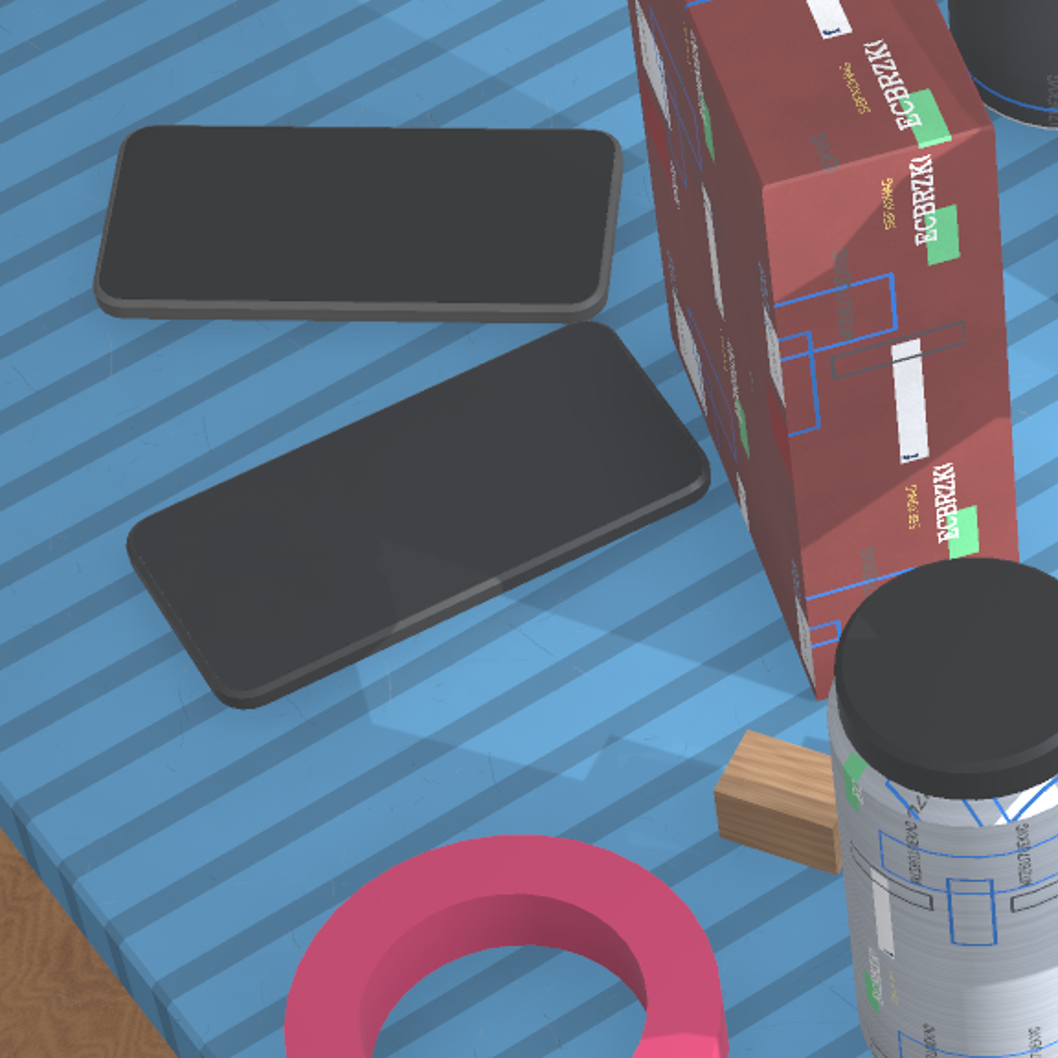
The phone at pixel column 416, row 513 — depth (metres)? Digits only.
1.55
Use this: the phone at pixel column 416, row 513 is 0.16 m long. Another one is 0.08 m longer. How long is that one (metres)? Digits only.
0.24
